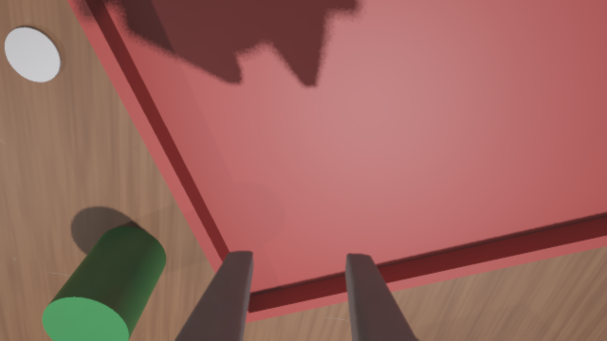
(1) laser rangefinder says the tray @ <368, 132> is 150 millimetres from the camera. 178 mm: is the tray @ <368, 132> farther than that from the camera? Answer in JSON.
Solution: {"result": false}
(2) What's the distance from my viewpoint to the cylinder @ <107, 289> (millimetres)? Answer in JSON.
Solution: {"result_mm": 145}
